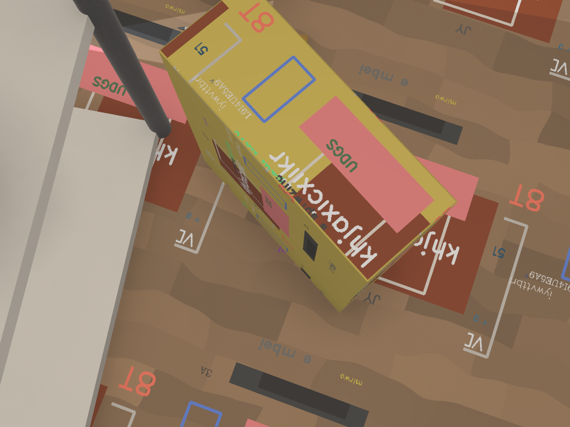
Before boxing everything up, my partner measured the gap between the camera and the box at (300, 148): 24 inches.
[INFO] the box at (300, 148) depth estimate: 24 inches
